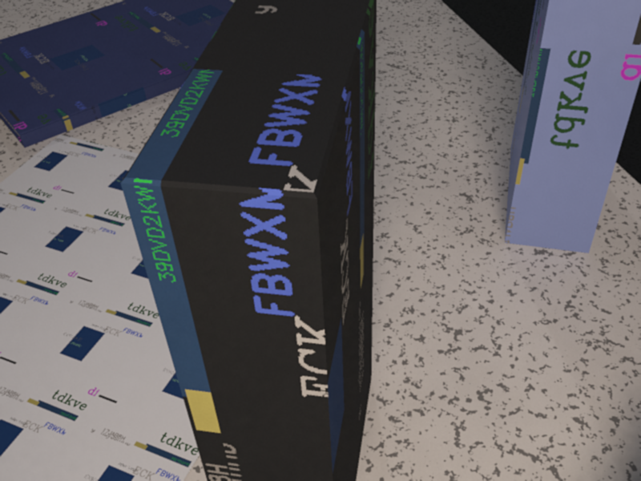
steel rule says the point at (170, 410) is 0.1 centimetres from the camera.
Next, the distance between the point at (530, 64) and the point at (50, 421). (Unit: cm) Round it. It comes to 28 centimetres.
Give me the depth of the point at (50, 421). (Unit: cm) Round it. Maybe 30 centimetres.
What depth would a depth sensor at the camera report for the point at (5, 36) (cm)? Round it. About 58 centimetres.
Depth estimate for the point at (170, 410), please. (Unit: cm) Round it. About 30 centimetres, going by the photo. Is 0.1 centimetres a typo?
